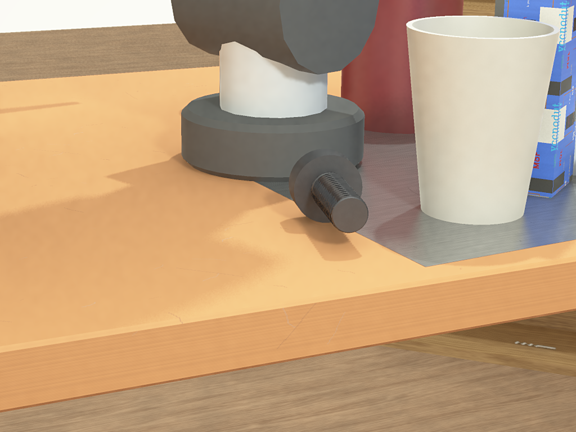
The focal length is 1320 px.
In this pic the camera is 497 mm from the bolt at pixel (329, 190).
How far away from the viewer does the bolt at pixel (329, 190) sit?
497 mm
